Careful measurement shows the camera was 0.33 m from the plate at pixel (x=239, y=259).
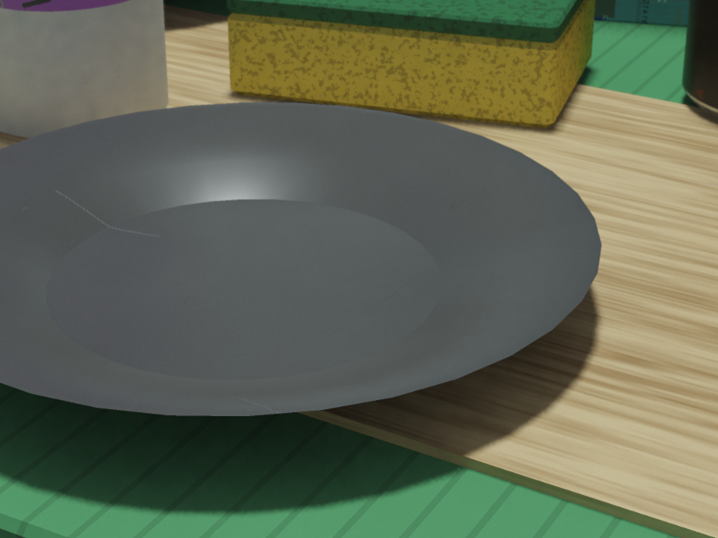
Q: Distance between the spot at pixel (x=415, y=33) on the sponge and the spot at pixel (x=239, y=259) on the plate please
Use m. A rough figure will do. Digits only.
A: 0.1
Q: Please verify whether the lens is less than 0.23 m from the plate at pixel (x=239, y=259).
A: Nope
